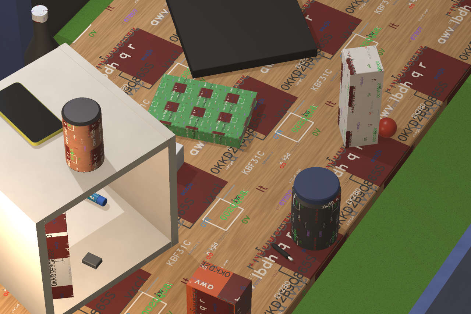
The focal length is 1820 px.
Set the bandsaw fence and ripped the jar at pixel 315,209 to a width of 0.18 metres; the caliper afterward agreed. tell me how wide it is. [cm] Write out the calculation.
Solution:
Physical size = 18.0 cm (given)
So the width is 18.0 cm.
